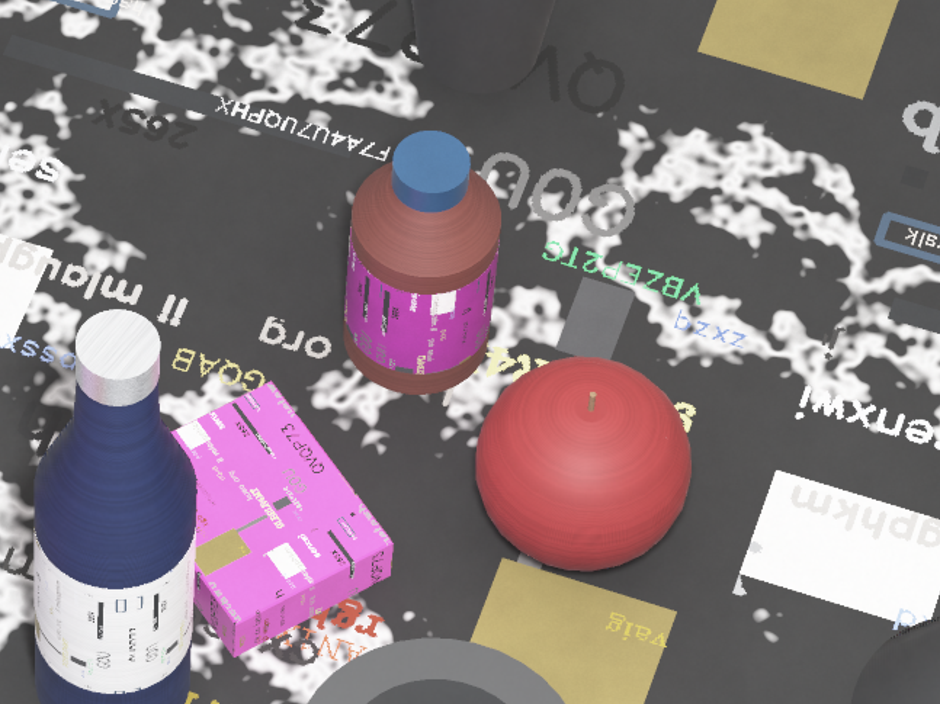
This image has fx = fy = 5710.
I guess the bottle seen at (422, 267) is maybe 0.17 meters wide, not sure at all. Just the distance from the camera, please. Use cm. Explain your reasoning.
Actual size ≈ 5.7 cm
Edge pixels: (349, 256), (495, 269)
Size in the image = √((495 - 349)² + (269 - 256)²) = 147 px
Depth = focal length × actual size / size in the image = 5710 × 5.7 / 147 = 221.4 cm
